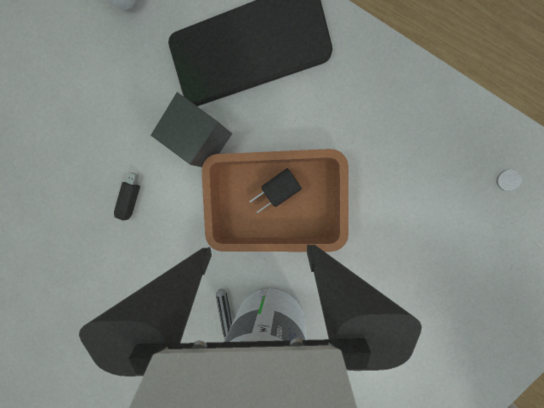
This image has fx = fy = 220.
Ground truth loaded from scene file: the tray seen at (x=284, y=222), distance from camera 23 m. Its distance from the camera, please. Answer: About 22.9 centimeters, going by the photo. Is 23 m a typo?
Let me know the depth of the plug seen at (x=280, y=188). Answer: 20.5 centimeters
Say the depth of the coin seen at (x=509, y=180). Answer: 20.5 centimeters
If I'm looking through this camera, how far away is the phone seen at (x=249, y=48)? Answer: 21.4 centimeters
